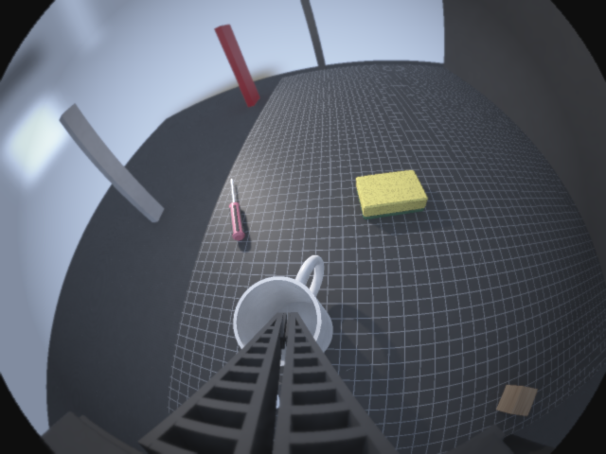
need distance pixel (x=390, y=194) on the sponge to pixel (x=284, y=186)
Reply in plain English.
Roughly 172 mm in a straight line.
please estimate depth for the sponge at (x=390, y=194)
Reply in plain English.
Its depth is about 249 mm.
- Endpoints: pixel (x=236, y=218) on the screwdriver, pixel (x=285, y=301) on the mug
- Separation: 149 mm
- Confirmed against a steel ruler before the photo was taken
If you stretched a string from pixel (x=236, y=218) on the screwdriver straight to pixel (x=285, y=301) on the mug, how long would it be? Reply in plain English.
The answer is 149 mm.
